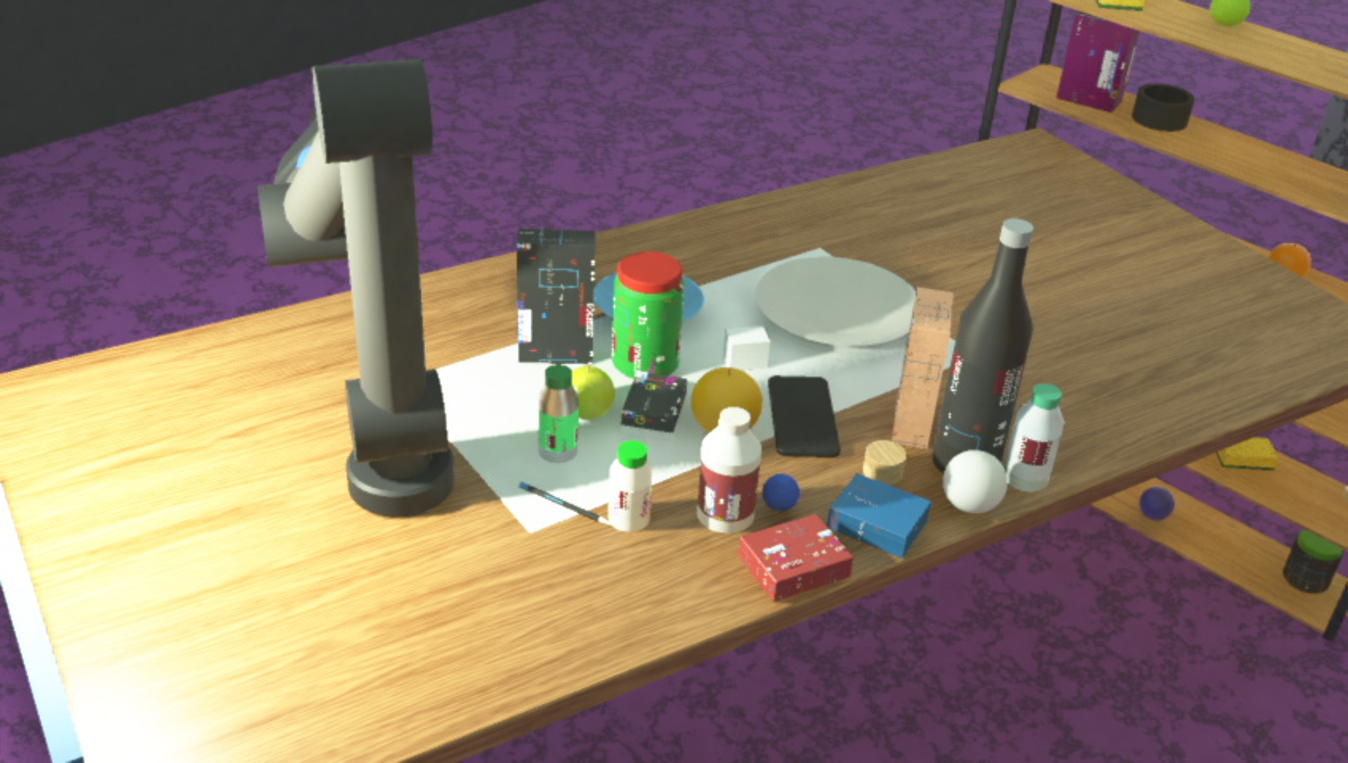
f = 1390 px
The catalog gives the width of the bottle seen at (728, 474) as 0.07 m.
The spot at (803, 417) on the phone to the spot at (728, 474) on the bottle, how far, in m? 0.28 m.
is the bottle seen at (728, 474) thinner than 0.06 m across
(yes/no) No.
